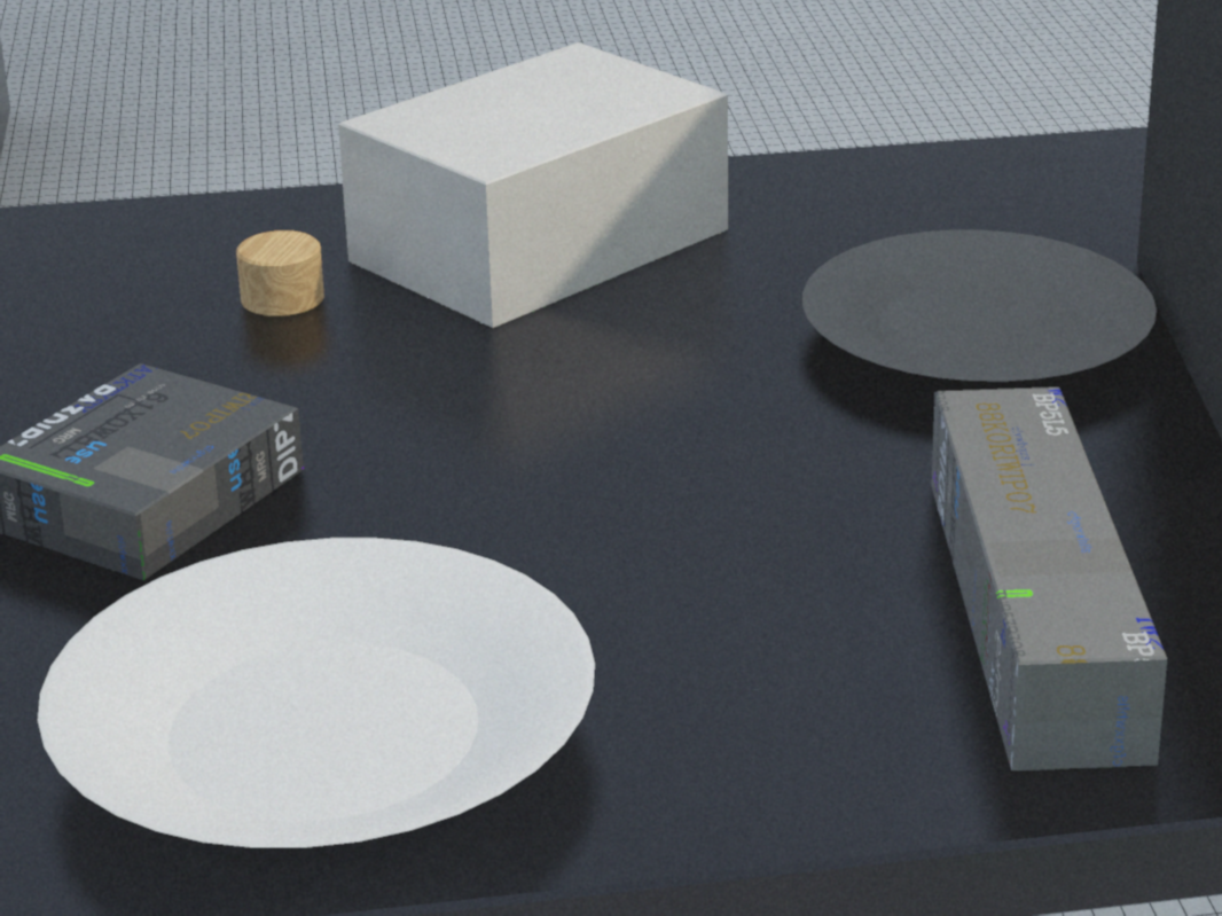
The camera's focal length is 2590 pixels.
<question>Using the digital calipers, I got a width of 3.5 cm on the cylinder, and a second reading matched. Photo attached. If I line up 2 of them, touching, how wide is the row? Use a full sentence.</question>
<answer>That comes to 7 cm.</answer>
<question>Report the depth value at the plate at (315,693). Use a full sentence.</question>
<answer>Seen from the camera, the plate at (315,693) lies at a depth of 85 cm.</answer>
